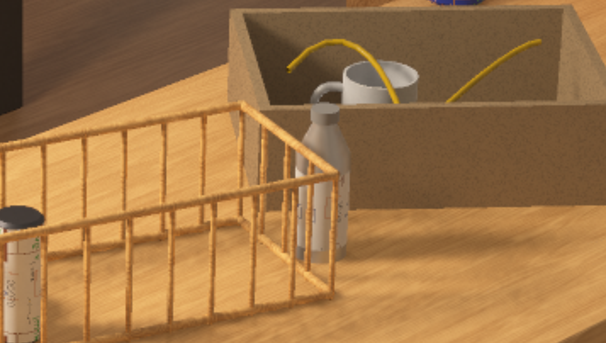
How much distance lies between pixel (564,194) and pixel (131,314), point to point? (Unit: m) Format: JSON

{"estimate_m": 0.59}

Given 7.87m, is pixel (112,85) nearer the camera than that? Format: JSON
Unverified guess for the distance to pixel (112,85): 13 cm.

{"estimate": true}

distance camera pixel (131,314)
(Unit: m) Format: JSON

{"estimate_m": 3.5}

